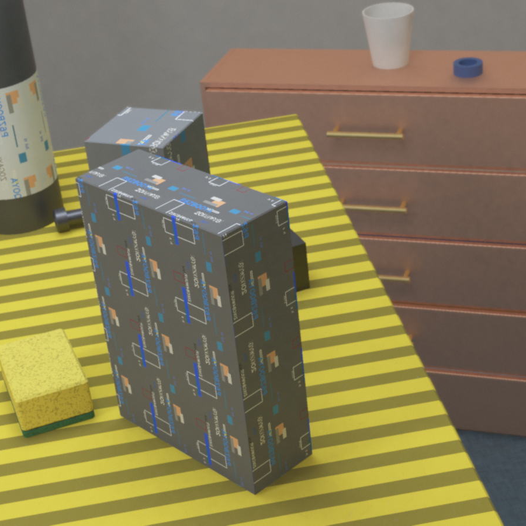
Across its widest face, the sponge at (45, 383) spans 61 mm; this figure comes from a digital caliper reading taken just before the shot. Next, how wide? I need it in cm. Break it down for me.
Physical size = 6.1 cm (as stated)
Answer: 6.1 cm
